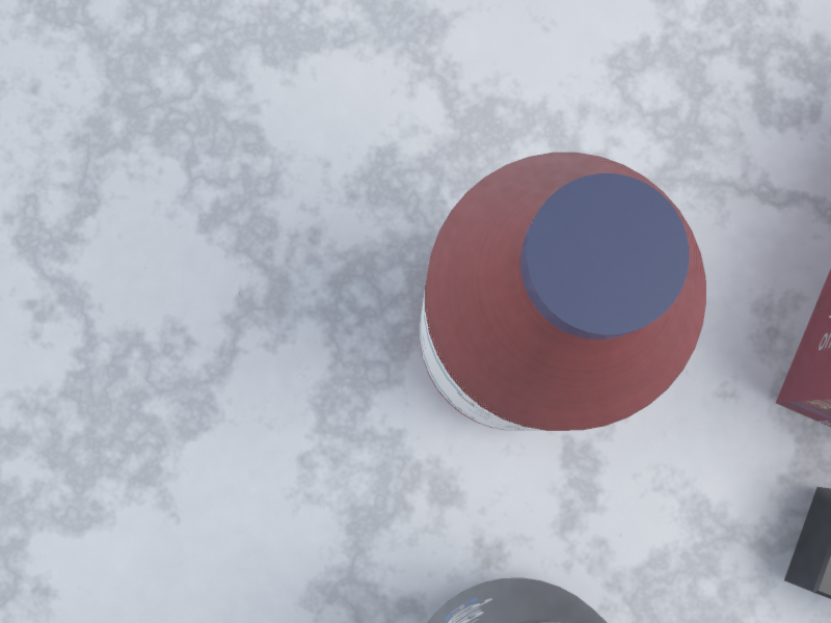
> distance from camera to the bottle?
I'd say 239 millimeters.
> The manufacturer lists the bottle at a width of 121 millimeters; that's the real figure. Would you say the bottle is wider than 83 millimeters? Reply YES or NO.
YES
